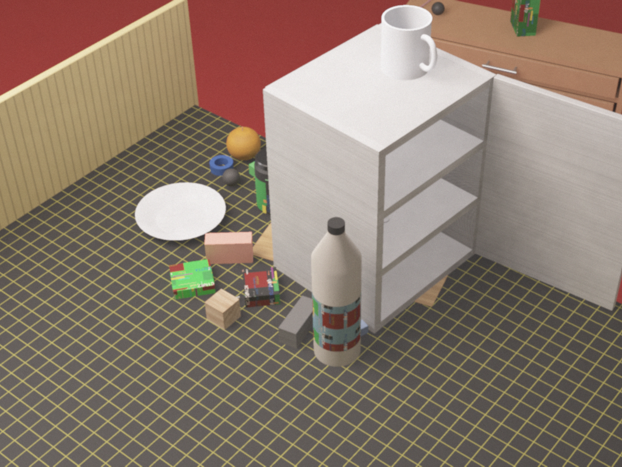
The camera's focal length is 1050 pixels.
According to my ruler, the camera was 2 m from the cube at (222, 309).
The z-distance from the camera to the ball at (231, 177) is 2.34 m.
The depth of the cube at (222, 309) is 2 m.
